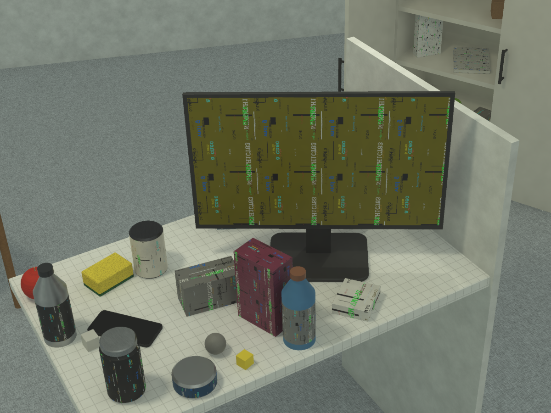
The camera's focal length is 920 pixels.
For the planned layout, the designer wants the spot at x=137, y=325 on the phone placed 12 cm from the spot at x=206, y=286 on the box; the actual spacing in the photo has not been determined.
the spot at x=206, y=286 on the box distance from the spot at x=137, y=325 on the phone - 16 cm
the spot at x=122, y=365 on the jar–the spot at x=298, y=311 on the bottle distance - 35 cm
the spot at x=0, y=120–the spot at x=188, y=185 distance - 106 cm
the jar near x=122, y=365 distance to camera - 165 cm
